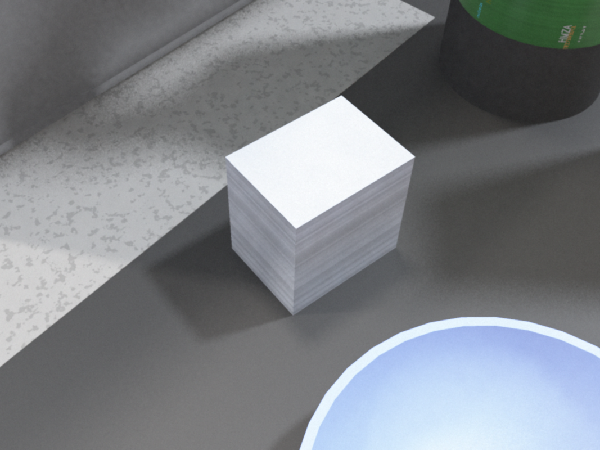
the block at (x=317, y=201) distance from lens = 9.1 inches
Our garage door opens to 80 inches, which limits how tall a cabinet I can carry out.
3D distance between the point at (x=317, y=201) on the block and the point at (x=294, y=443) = 3 inches
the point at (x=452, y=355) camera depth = 9 inches
